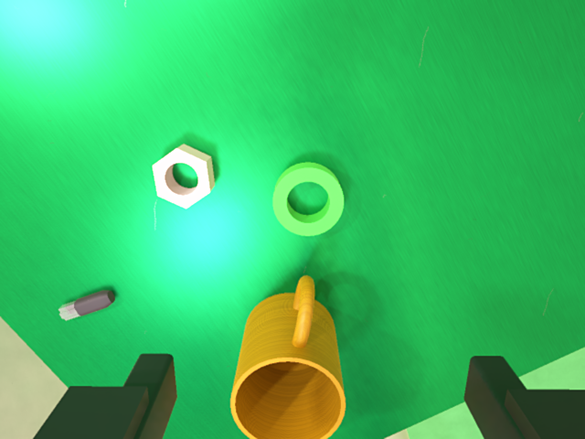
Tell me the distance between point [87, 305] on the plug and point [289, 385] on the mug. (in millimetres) 180
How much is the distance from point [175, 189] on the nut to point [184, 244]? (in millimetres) 51
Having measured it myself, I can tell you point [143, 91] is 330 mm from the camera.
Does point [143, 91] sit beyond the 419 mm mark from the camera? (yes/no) no
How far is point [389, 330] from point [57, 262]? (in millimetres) 298
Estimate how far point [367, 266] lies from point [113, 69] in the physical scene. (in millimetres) 254
